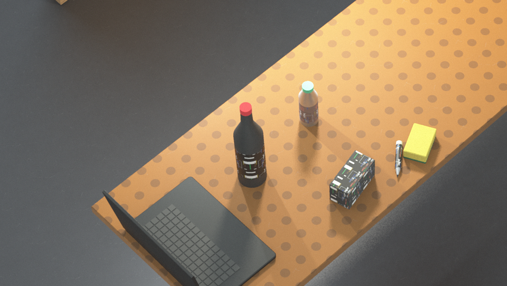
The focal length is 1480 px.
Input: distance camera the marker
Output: 12.6 ft.
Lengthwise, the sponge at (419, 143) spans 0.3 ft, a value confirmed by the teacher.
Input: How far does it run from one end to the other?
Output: 0.3 ft.
